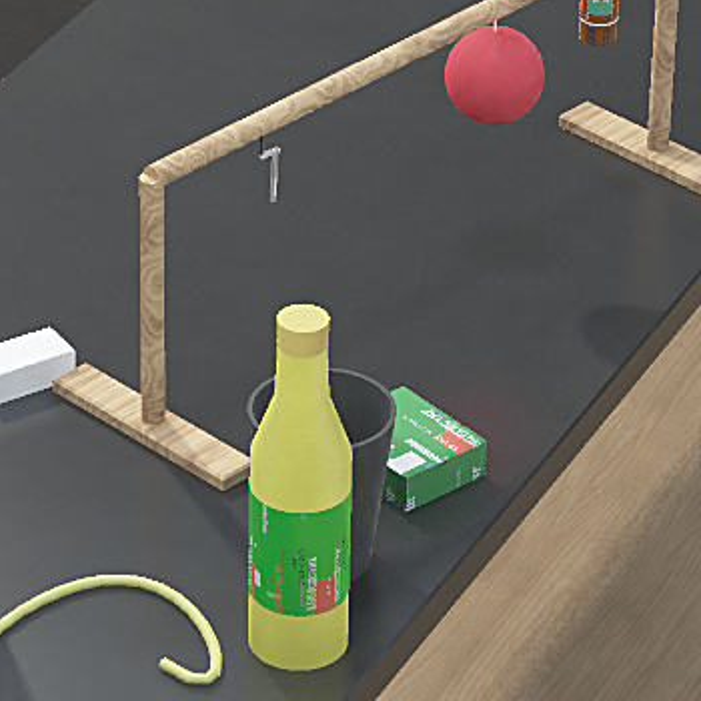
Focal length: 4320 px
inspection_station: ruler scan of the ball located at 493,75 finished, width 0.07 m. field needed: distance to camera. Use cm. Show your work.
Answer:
Physical size ~ 7.0 cm (from the question)
Edge pixels: (445, 75), (543, 75)
Size in the image = 543 - 445 = 98 px
Distance from the camera = focal length * physical size / size in the image = 4320 * 7.0 / 98 = 308.6 cm
